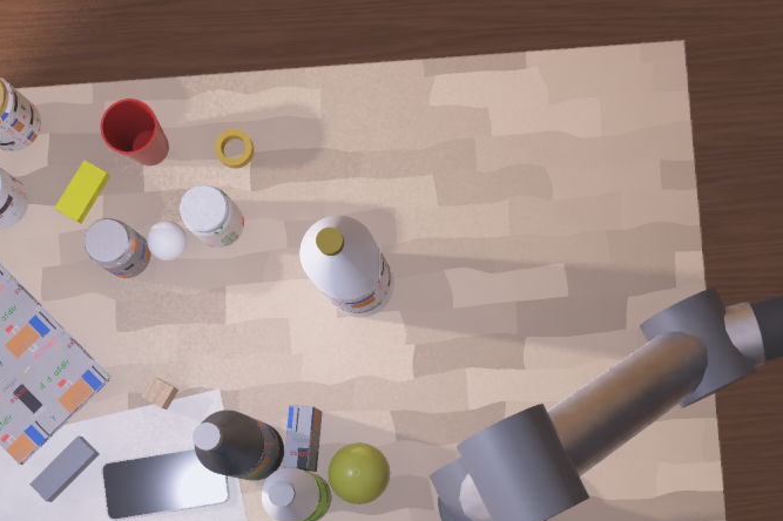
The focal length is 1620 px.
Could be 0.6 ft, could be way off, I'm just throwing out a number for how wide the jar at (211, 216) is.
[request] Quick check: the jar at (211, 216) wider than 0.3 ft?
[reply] no
